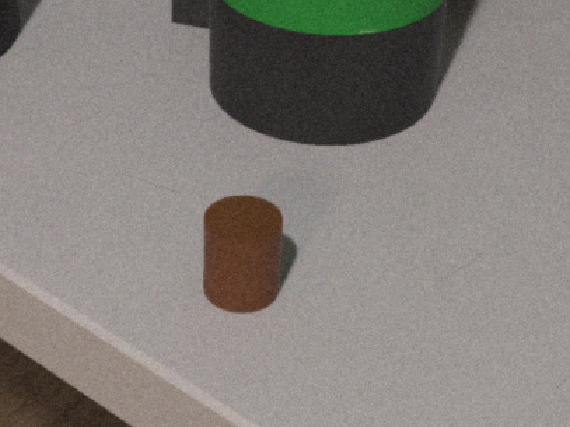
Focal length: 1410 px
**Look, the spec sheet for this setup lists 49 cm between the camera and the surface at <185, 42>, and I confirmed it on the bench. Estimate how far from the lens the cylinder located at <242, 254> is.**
36.6 cm

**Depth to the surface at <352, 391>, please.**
35.7 cm

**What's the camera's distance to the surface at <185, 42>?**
49 cm

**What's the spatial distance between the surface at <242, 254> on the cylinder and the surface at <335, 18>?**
8.8 cm

